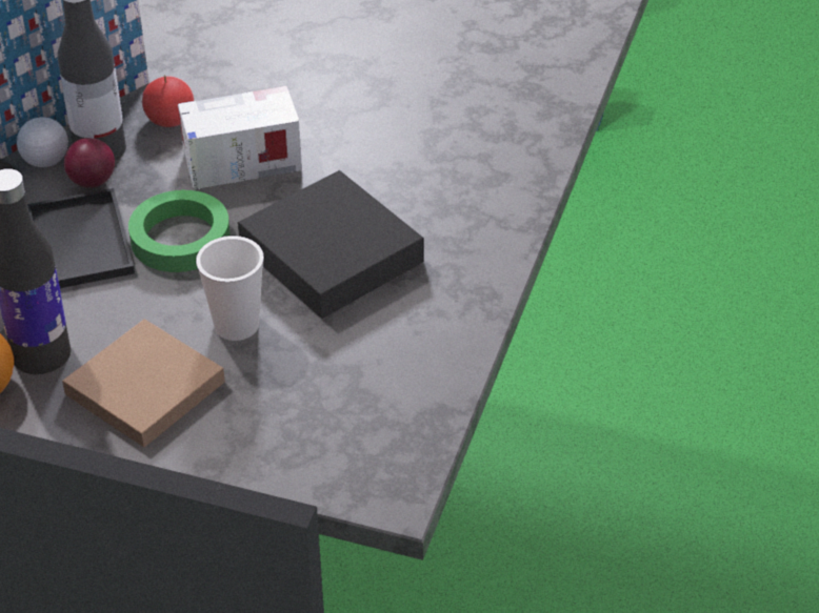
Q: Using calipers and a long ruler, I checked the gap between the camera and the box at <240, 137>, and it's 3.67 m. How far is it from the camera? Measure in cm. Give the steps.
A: Depth = 367.0 cm (from the question)
Answer: 367.0 cm
